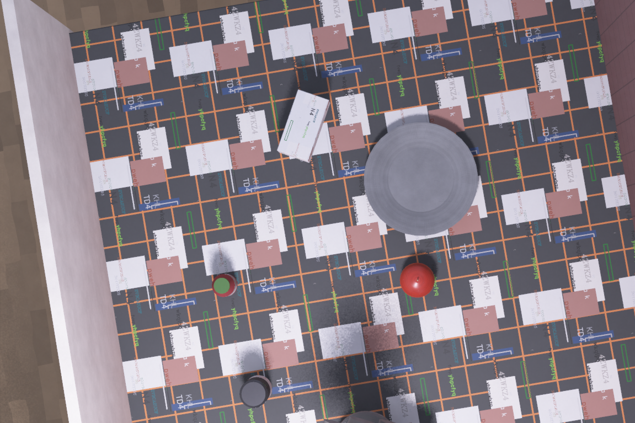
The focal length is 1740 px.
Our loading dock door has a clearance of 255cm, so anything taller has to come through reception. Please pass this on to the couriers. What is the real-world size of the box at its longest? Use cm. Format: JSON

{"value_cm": 12}

